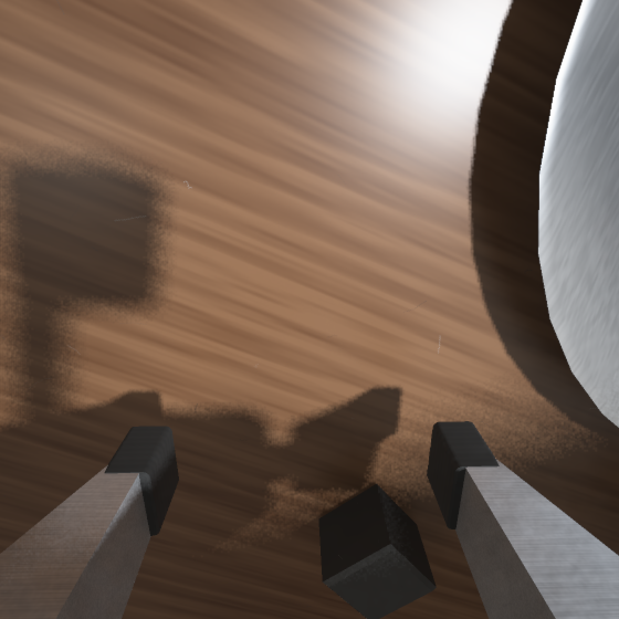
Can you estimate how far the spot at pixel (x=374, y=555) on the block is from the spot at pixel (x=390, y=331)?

71 mm

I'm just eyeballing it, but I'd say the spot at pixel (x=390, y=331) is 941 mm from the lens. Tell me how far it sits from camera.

128 mm

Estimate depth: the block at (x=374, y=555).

128 mm

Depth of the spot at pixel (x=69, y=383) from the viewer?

132 mm

